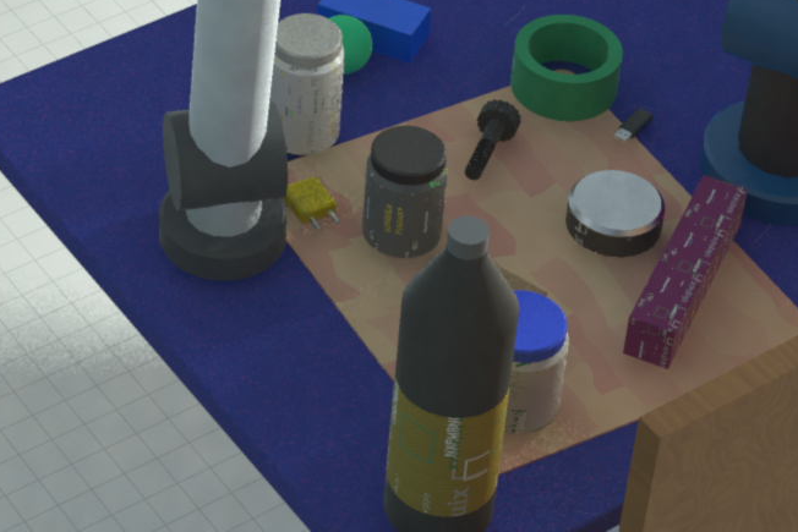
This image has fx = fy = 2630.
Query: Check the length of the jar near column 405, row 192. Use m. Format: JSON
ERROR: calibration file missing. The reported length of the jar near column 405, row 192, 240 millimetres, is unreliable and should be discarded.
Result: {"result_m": 0.12}
